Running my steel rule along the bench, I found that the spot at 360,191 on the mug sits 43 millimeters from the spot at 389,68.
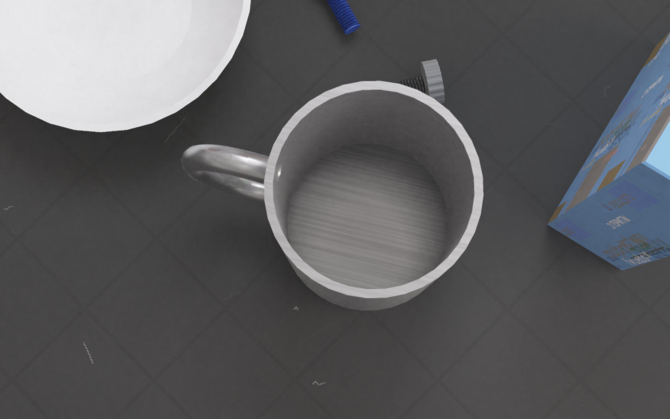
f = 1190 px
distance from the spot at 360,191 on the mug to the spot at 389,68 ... 43 millimeters
